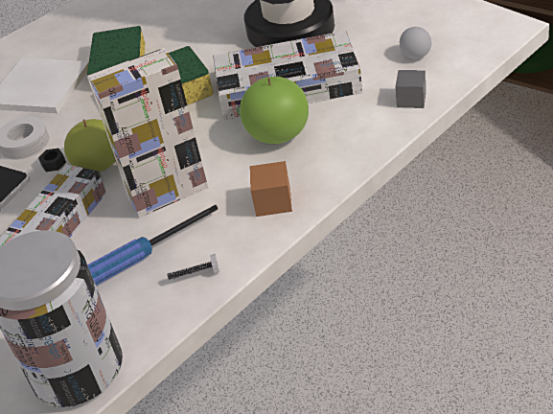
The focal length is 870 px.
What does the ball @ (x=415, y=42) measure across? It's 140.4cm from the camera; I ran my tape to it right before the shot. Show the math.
Depth = 140.4 cm (as stated)
Edges: (400, 43), (430, 43)
Apparent size = 430 - 400 = 30 px
Real size = depth * apparent size / focal length = 140.4 * 30 / 870 = 4.8 cm
